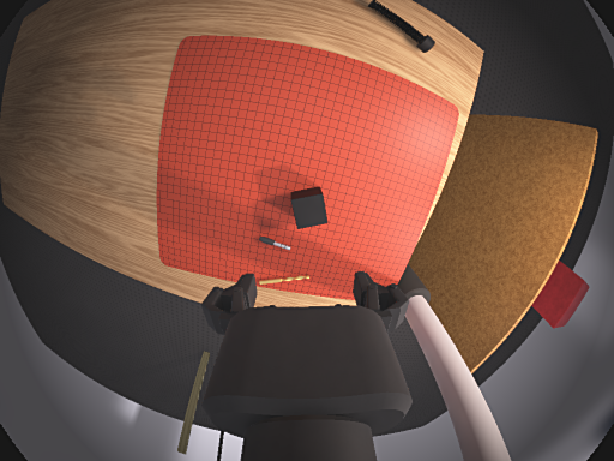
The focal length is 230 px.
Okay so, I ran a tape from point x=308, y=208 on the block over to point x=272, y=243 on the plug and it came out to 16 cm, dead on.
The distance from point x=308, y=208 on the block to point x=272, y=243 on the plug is 16 cm.
